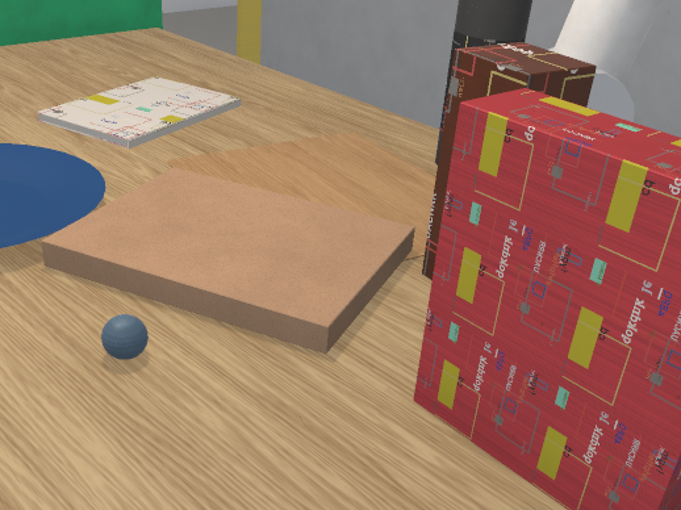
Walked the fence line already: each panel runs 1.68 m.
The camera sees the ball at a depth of 0.53 m.
